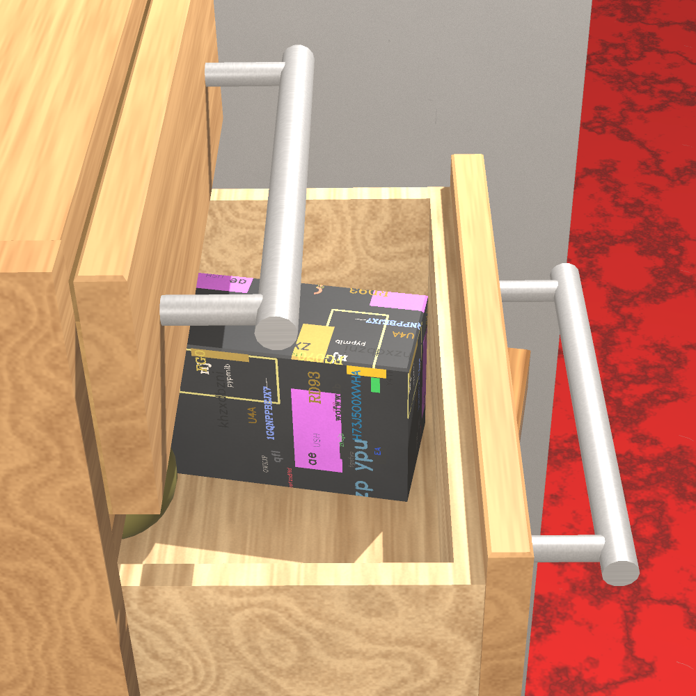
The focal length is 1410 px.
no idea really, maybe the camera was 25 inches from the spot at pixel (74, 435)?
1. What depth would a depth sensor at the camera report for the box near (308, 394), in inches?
18.2 inches
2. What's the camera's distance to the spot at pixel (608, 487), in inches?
16.9 inches
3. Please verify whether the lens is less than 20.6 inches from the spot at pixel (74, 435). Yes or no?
Yes
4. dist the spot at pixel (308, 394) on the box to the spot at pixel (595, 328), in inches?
57.7 inches
